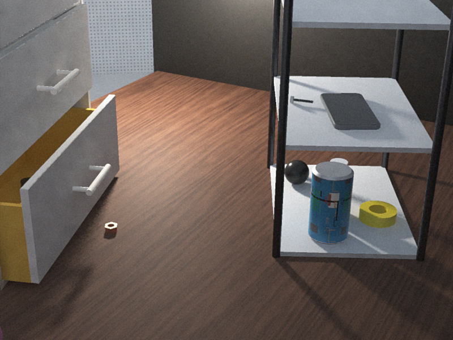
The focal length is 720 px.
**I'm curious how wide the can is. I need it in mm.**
The can: about 64 millimetres.

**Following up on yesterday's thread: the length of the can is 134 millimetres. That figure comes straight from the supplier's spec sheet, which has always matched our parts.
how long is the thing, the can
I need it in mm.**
It's 134 millimetres, as stated.

